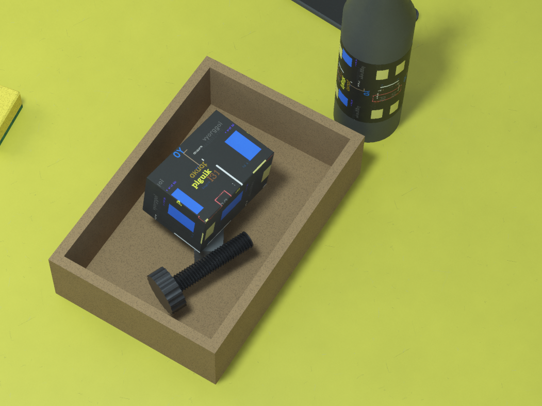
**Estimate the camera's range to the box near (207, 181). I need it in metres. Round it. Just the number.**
1.6

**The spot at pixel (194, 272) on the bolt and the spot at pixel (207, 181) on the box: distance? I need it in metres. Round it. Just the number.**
0.1

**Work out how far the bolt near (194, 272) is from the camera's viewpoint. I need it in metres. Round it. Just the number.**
1.6

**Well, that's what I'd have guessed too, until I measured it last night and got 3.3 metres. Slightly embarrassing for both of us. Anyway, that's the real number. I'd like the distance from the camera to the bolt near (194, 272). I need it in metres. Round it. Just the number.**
3.3

